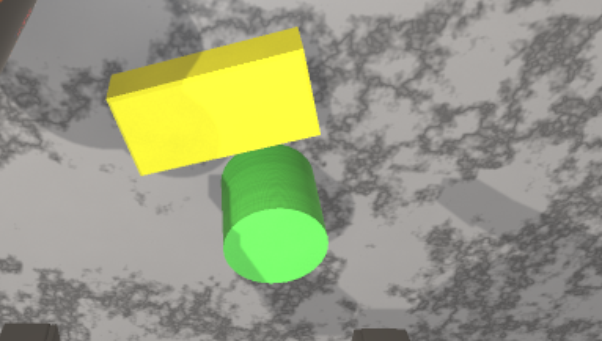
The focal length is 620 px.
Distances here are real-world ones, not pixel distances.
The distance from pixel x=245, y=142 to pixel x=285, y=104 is 19 millimetres.
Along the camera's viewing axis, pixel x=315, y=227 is 215 millimetres out.
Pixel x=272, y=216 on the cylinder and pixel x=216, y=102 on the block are 42 millimetres apart.
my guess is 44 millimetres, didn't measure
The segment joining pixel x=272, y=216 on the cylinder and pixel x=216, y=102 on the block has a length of 42 millimetres.
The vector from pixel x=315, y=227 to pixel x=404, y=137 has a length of 55 millimetres.
